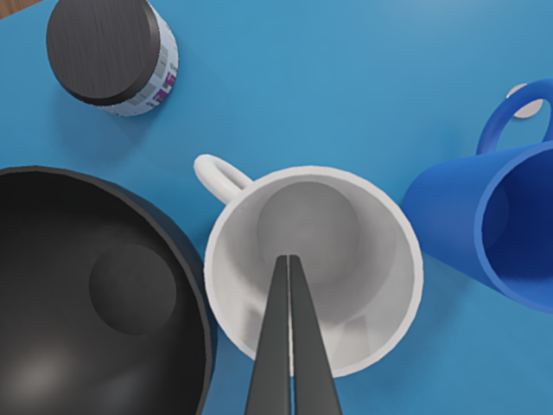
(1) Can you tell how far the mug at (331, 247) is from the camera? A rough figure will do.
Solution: 8 inches
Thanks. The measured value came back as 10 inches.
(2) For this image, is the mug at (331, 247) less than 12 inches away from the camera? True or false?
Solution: true
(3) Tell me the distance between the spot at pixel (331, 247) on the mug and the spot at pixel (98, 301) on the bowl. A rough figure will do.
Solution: 10 inches
